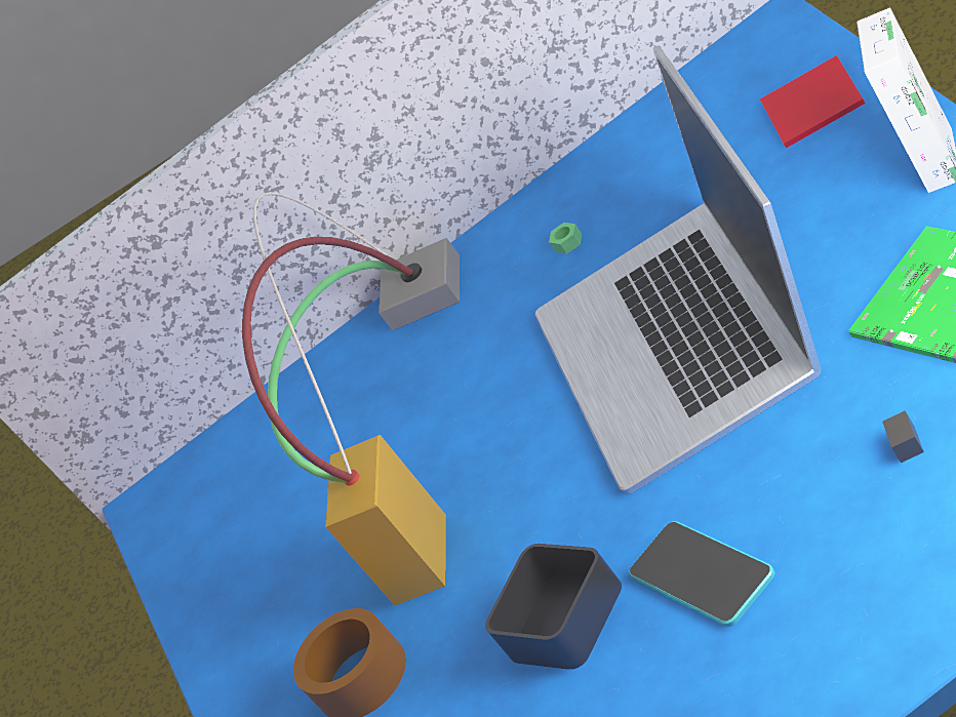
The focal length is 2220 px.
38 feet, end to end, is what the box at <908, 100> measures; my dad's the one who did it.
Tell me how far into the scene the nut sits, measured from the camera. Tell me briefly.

Approximately 8.4 feet.

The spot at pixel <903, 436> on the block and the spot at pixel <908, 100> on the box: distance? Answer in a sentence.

They're about 1.2 feet apart.

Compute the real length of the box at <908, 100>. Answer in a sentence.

I think there's been a mix-up: it looks like 0.6 feet, not 38 feet.

